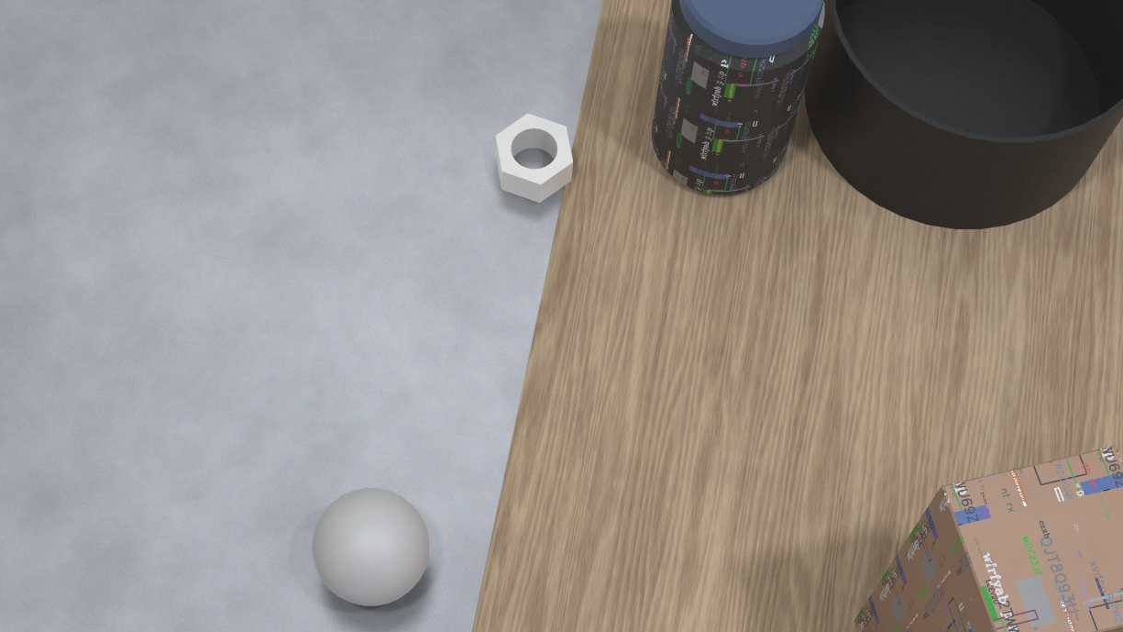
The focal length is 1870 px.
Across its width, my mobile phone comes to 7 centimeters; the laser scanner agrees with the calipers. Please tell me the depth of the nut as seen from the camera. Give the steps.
Actual size ≈ 4.0 cm
Opposite edges: (497, 164), (570, 151)
Size in the image = √((570 - 497)² + (164 - 151)²) = 74 px
Distance = focal length × actual size / size in the image = 1870 × 4.0 / 74 = 101.1 cm
